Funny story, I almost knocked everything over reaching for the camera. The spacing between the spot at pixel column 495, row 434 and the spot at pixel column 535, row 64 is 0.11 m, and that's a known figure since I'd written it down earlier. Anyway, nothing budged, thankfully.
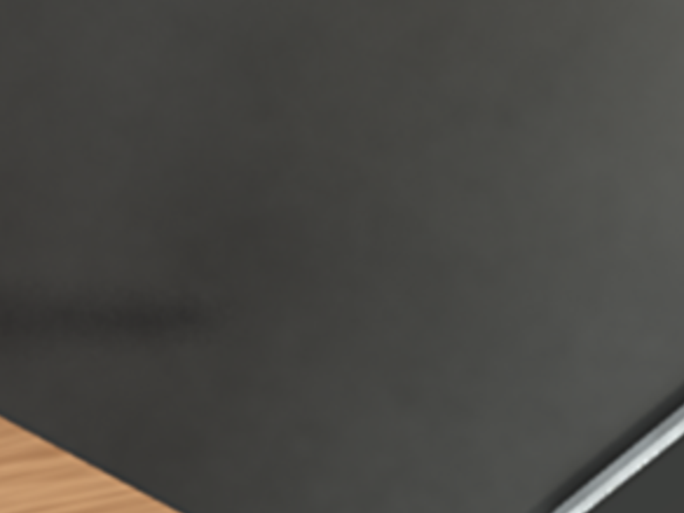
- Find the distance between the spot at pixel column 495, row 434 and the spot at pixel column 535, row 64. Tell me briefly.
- 0.11 m
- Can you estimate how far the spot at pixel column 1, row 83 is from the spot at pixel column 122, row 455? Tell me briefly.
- I get 0.112 m.
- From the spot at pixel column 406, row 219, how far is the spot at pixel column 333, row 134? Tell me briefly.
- Straight line: 0.029 m.
